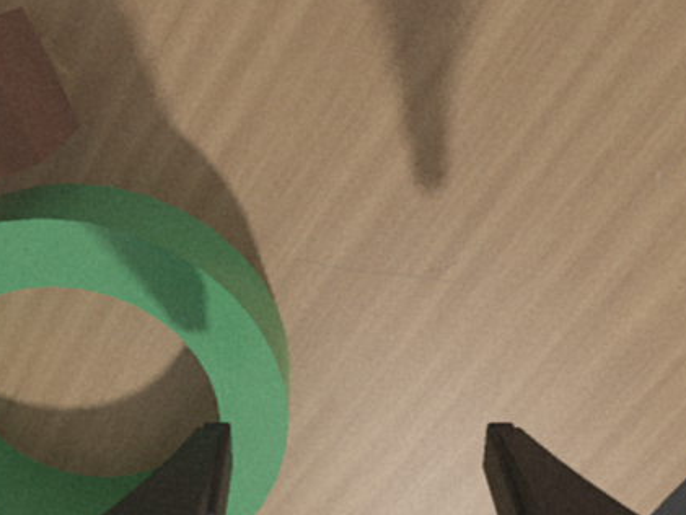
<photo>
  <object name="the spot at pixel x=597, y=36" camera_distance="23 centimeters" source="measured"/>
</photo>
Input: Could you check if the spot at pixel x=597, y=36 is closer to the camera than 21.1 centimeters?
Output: no
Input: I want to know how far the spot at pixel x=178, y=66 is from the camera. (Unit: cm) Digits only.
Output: 22.8
